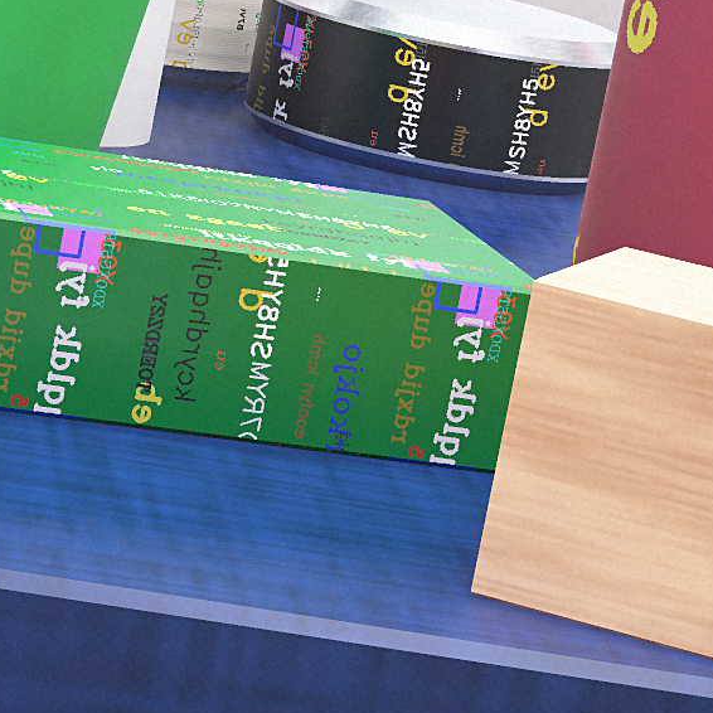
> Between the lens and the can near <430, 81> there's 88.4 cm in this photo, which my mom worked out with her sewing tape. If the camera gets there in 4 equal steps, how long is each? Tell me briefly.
That comes to 22.1 cm.
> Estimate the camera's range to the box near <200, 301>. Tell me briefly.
The depth is 59.3 cm.
